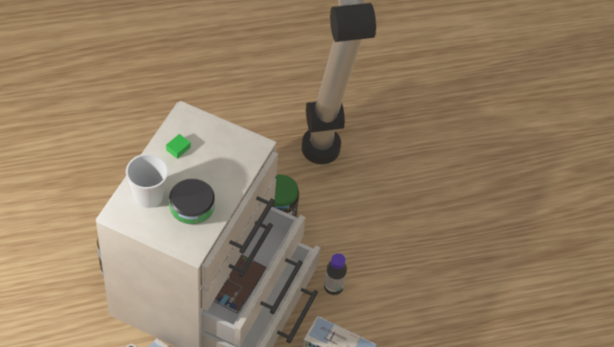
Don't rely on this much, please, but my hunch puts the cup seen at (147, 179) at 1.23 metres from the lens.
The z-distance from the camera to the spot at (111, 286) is 2.51 metres.
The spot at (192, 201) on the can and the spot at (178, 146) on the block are 0.14 metres apart.
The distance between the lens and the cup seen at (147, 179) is 2.36 metres.
